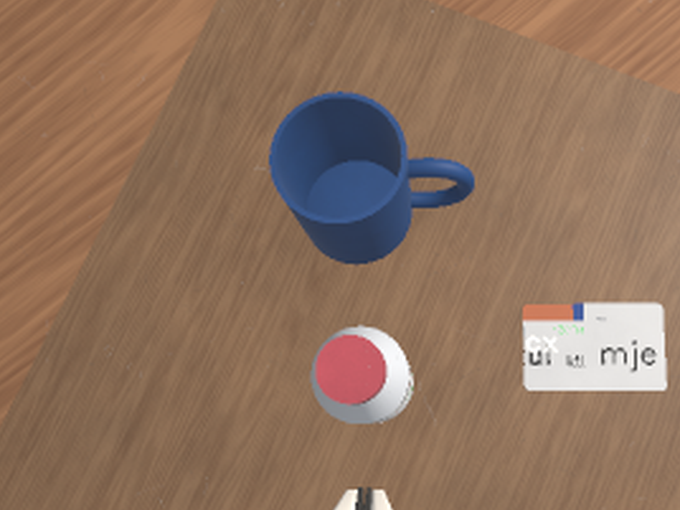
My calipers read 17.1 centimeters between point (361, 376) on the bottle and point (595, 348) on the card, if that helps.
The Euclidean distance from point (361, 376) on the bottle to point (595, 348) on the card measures 17.1 centimeters.
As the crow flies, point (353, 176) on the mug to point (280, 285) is 8.5 centimeters.
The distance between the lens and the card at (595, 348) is 32.4 centimeters.
